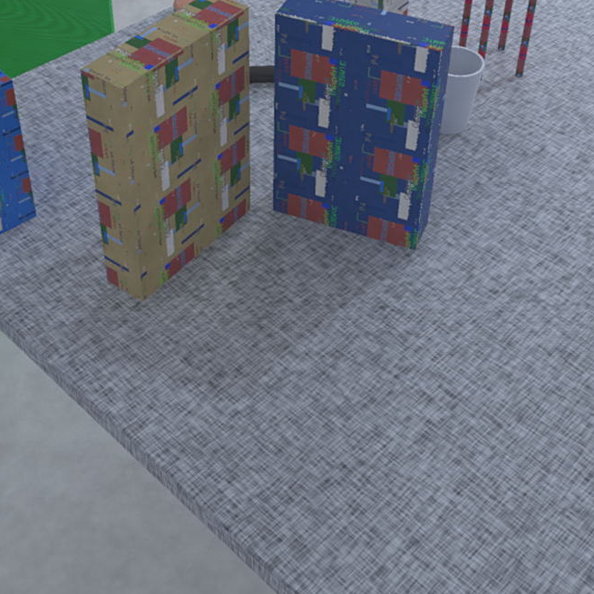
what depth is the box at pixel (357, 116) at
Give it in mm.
1143
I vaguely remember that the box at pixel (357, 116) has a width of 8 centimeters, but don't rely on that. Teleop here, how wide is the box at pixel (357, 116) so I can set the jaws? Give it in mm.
191
